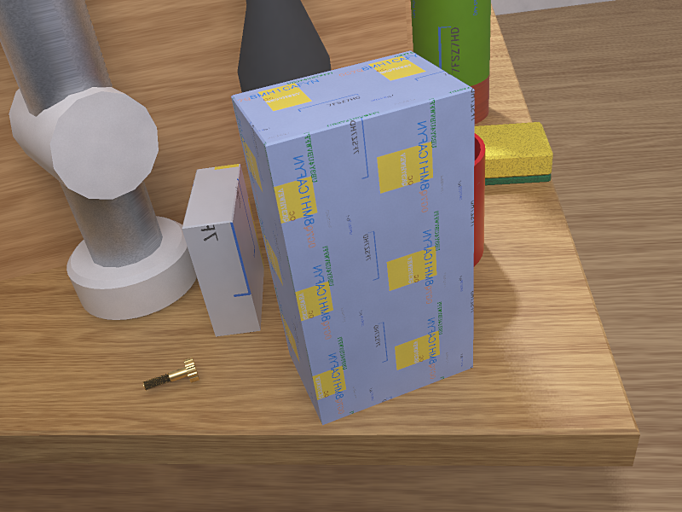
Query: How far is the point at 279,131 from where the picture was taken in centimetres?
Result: 25.8
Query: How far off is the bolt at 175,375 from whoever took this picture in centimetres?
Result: 38
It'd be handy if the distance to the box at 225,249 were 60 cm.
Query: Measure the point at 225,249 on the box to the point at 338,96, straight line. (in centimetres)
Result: 13.4
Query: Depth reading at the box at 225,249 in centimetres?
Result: 37.7
